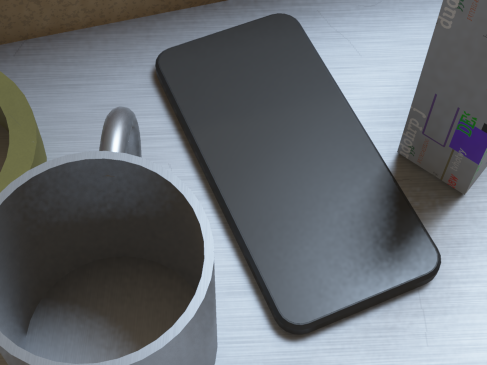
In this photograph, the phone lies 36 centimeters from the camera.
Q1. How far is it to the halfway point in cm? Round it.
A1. 18 centimeters

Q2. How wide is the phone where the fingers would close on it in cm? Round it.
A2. 7 centimeters

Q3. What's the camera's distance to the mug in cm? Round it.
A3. 34 centimeters

